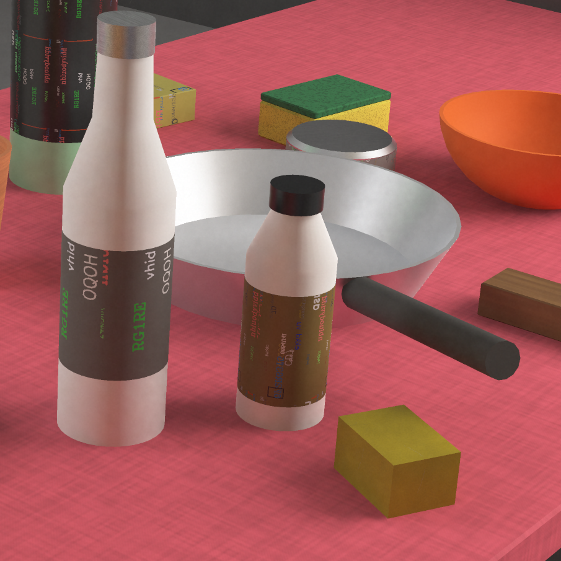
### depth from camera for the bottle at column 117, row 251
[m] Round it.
0.96 meters

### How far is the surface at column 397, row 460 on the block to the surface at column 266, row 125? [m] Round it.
0.59 meters

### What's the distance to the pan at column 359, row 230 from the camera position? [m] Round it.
1.31 meters

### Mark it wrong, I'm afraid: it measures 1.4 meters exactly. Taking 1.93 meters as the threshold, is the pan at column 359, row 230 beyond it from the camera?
no

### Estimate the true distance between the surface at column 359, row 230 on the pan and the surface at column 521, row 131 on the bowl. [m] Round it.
0.24 meters

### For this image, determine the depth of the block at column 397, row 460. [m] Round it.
1.01 meters

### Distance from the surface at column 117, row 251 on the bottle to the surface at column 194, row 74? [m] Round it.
0.76 meters

